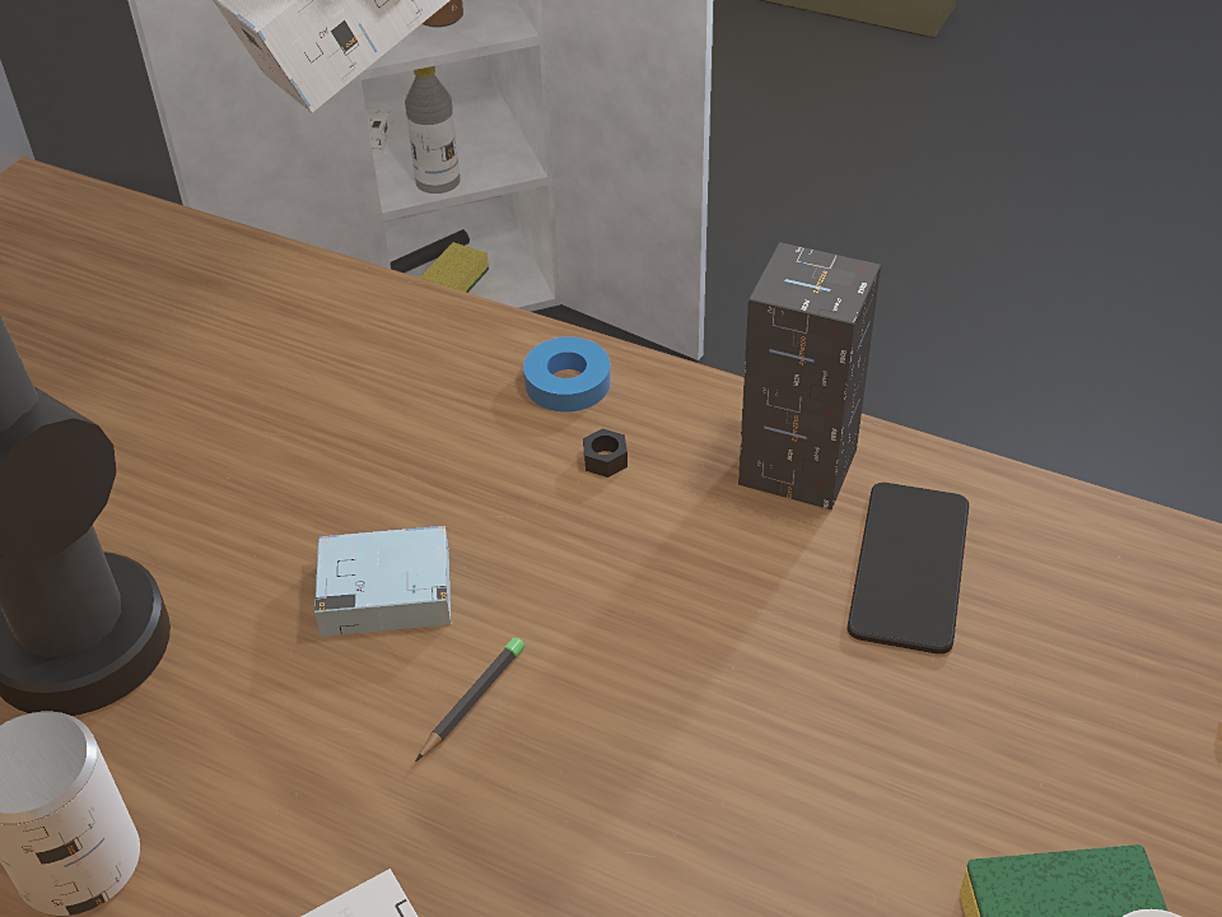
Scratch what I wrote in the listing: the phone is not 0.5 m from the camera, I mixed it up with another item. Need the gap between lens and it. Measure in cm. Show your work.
Physical size: about 7.0 cm
Endpoints: (859, 559), (960, 576)
Size in the image = sqrt((960 - 859)^2 + (576 - 559)^2) = 102 px
Focal length: about 1500 px
Depth = focal length * physical size / size in the image = 1500 * 7.0 / 102 = 102.9 cm
